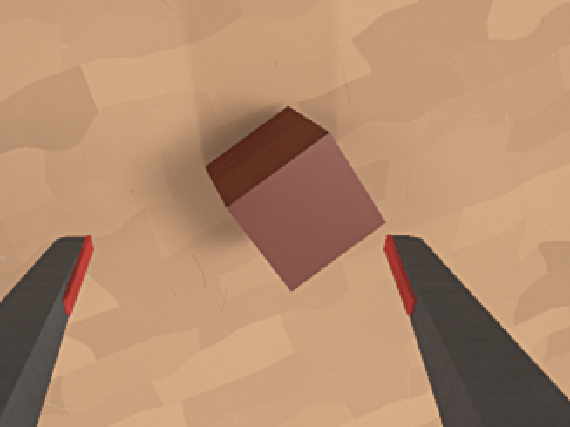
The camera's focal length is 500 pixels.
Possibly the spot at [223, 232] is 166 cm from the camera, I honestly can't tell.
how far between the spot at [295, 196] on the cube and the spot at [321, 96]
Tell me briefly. roughly 5.6 cm
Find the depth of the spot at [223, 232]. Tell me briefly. Approximately 22.1 cm.
